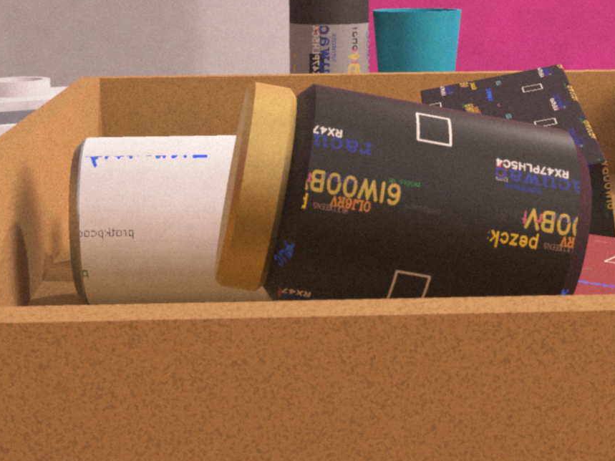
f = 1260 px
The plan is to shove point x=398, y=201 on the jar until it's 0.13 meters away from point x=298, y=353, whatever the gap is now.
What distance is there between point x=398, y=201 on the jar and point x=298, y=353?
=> Approximately 0.091 meters.
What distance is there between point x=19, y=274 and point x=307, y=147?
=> Approximately 0.225 meters.
